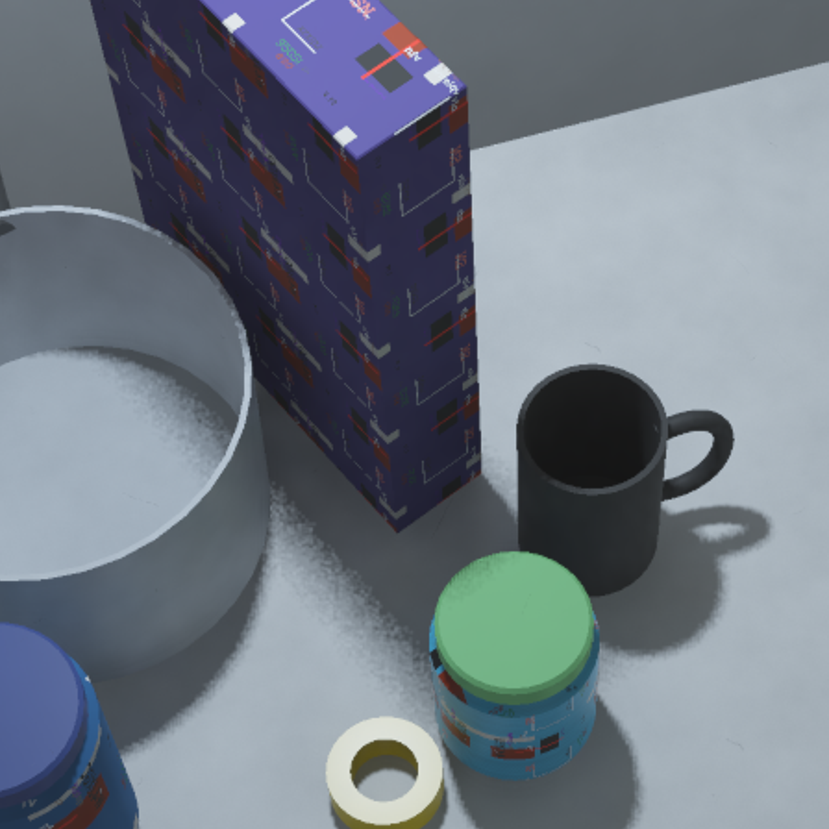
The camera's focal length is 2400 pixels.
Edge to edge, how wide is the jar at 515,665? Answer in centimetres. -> 7.3
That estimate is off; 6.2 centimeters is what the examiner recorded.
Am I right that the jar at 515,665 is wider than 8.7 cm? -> no
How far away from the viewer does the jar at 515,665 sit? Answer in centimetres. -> 88.8
